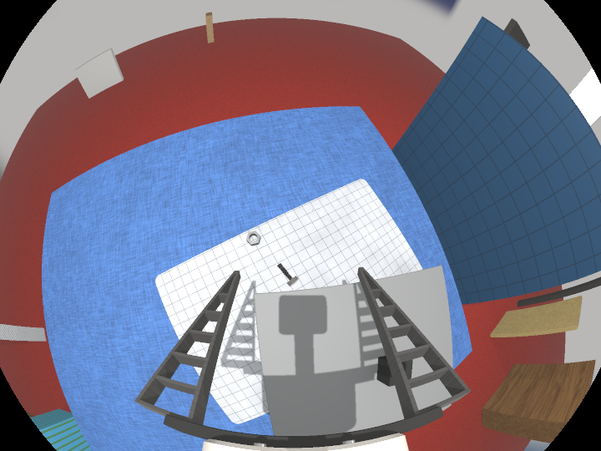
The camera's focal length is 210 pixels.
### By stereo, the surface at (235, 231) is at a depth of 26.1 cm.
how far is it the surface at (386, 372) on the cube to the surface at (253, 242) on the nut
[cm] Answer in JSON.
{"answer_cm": 20.6}

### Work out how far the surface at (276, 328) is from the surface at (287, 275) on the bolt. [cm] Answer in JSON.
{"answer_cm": 8.3}

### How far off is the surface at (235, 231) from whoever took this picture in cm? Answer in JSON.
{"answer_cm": 26.1}

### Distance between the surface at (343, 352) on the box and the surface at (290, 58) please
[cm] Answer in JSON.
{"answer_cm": 250.3}

